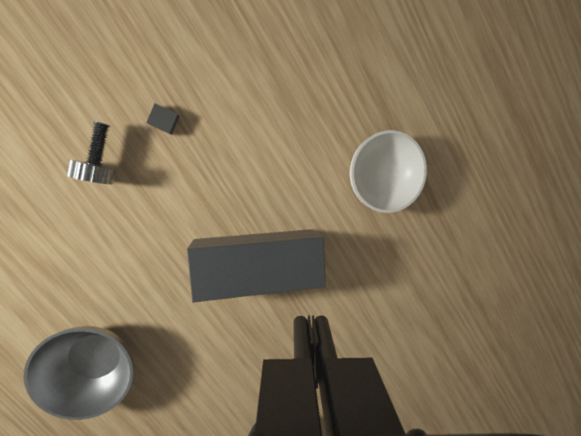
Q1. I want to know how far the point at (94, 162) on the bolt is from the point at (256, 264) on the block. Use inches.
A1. Approximately 7.3 inches.

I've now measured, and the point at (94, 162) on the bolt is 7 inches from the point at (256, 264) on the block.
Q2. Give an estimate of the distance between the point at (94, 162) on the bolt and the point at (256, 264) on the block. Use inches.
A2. 7 inches, going by the figure you gave.

